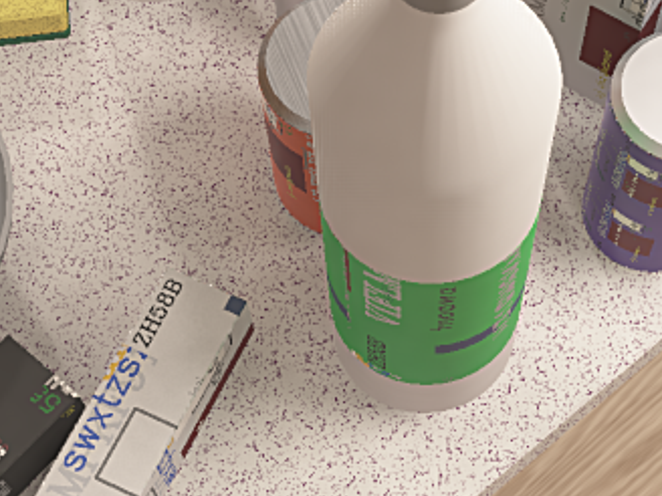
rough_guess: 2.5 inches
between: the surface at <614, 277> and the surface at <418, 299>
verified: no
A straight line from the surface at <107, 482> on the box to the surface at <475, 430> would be 6.7 inches long.
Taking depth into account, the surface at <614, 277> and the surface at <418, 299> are 7.2 inches apart.
